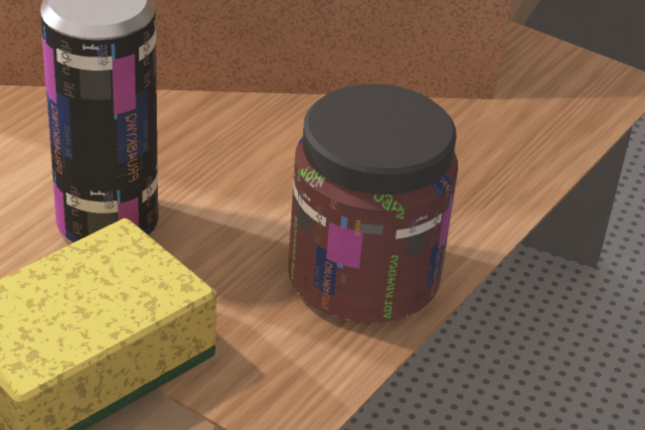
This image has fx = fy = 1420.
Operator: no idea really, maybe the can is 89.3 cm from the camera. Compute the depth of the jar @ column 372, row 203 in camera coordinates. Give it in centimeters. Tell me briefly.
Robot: Its depth is about 63.4 cm.
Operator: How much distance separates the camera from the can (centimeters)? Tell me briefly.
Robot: Around 66.2 cm.
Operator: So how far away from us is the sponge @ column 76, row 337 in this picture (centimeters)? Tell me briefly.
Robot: The sponge @ column 76, row 337 sits about 61.7 cm away.
